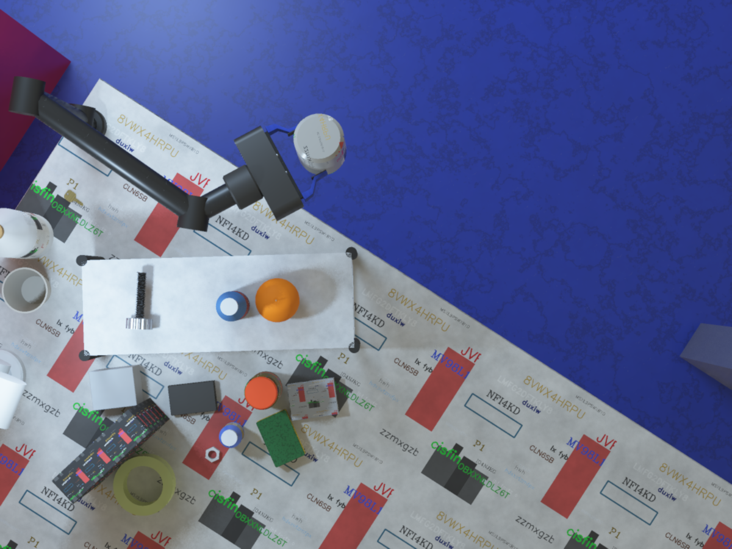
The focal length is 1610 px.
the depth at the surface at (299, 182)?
398 cm

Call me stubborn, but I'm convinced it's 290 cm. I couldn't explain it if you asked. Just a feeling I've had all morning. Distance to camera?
398 cm

